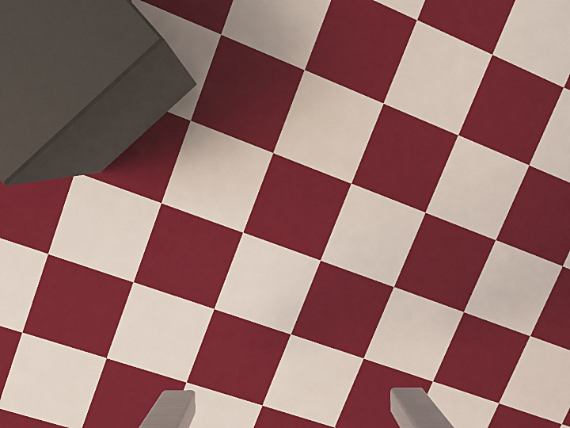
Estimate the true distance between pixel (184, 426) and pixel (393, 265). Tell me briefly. The distance from pixel (184, 426) to pixel (393, 265) is 11.4 cm.
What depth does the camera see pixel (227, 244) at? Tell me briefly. Relative to the camera, pixel (227, 244) sits at a depth of 18.9 cm.
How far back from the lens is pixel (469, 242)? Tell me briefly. Measured from the camera, pixel (469, 242) is 19.9 cm away.
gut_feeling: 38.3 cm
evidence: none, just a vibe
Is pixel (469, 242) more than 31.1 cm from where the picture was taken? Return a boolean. False
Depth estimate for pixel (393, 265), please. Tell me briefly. Pixel (393, 265) has a depth from the camera of 19.7 cm.
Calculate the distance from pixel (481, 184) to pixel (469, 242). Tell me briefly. The distance from pixel (481, 184) to pixel (469, 242) is 2.8 cm.
